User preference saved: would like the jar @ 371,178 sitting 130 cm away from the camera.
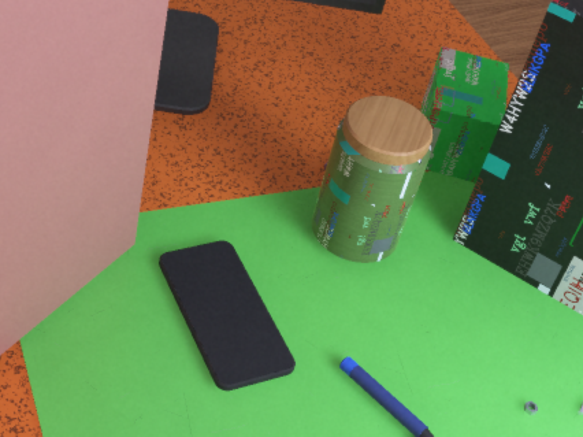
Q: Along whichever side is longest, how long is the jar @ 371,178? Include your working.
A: Depth ≈ 100.9 cm
Edge pixels: (344, 258), (398, 99)
Size in the image = √((398 - 344)² + (258 - 99)²) = 168 px
Focal length ≈ 1130 px
Physical size = depth · size in the image / focal length = 100.9 · 168 / 1130 = 15.0 cm
